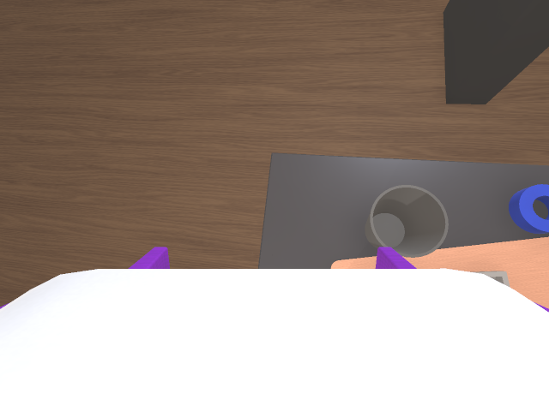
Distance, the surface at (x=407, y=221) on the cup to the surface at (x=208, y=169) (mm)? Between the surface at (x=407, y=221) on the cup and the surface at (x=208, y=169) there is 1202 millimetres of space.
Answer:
It comes to 1202 millimetres.
